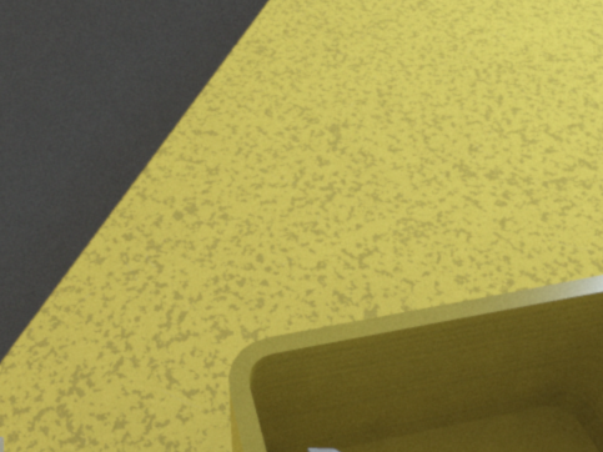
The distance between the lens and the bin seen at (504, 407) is 25.4 centimeters.
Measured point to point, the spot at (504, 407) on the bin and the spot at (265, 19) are 36.3 centimeters apart.
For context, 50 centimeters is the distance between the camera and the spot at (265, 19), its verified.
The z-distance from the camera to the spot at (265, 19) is 50 centimeters.
